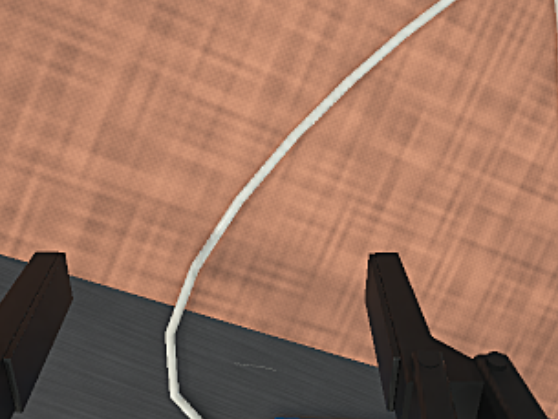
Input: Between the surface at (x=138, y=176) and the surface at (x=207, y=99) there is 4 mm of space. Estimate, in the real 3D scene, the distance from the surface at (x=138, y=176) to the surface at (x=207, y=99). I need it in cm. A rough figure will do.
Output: Roughly 4 cm. The 4 mm figure must have the wrong number or unit.
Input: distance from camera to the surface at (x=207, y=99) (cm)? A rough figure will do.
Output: The depth is 21 cm.
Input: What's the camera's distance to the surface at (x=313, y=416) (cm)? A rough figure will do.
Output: Estimated at 26 cm.
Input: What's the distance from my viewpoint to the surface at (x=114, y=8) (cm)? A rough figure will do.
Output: I'd say 20 cm.
